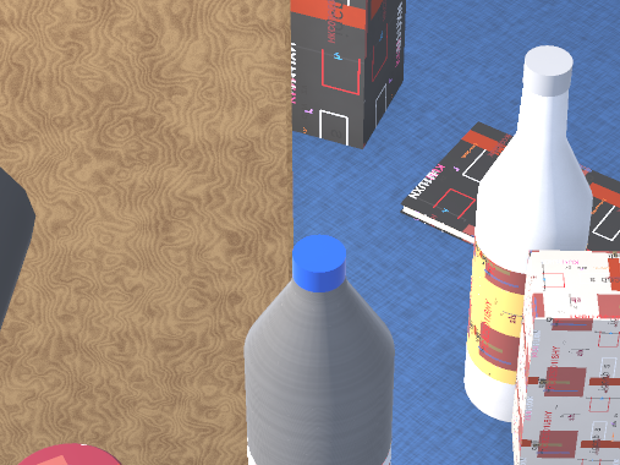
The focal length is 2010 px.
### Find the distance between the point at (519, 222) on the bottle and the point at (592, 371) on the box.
107 mm

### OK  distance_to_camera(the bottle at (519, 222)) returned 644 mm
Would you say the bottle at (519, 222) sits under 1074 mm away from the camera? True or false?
True

